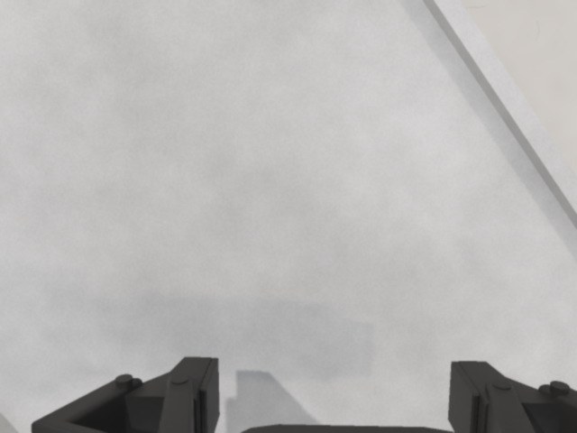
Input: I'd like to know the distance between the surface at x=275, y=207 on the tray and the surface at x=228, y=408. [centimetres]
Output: Around 7.6 centimeters, point to point.
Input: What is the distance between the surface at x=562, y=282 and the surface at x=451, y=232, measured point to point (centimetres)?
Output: The distance is about 4.3 centimeters.
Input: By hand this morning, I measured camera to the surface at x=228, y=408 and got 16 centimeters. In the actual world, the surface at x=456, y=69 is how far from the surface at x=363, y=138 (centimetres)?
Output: Straight line: 3.4 centimeters.
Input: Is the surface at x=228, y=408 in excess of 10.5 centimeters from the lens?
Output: yes
